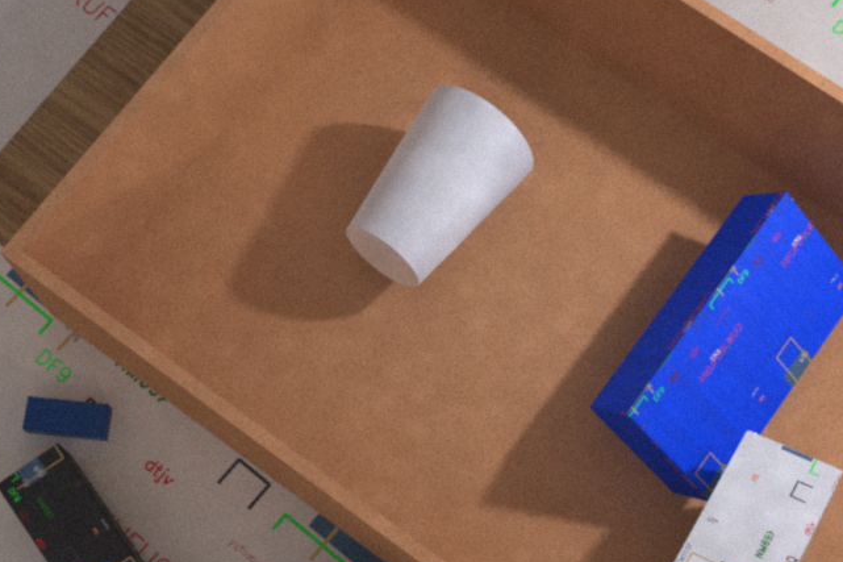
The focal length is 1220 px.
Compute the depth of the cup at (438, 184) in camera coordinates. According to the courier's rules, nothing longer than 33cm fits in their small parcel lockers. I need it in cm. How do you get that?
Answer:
Real size ≈ 13.1 cm
Edges: (366, 260), (499, 110)
Size in pixels = √((499 - 366)² + (260 - 110)²) = 200 px
Depth = focal length · real size / size in pixels = 1220 · 13.1 / 200 = 79.9 cm
